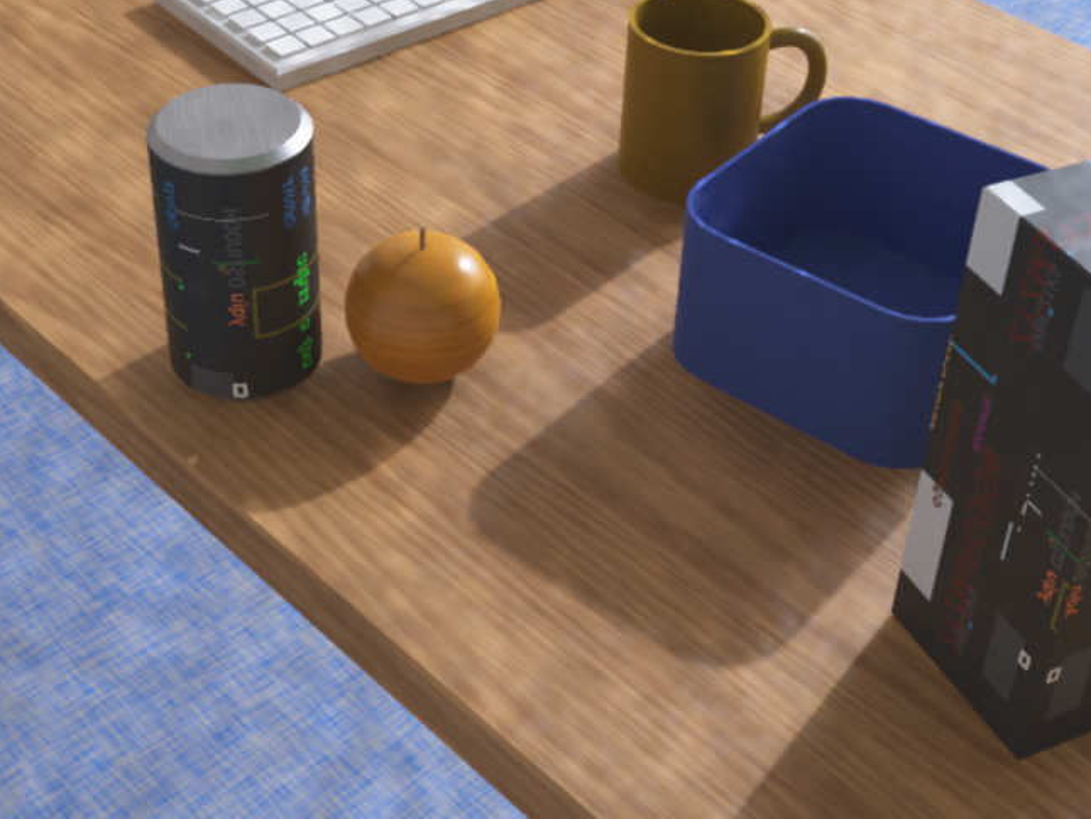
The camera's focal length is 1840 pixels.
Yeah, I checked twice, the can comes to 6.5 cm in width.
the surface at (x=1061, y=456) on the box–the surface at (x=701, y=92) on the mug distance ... 35 cm
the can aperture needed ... 6.5 cm
